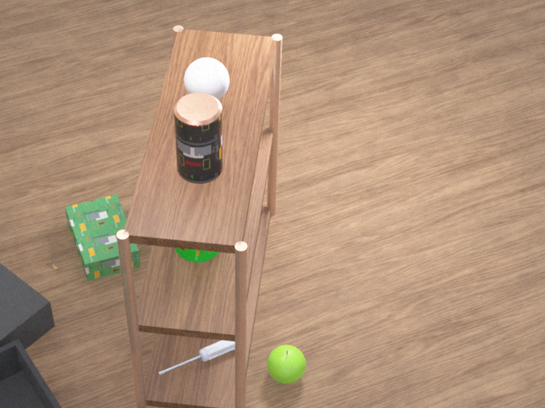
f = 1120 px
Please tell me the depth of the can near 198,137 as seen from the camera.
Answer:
about 5 ft
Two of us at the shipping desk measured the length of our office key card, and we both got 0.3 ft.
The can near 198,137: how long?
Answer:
about 0.4 ft
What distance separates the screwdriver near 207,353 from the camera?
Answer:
about 6.1 ft
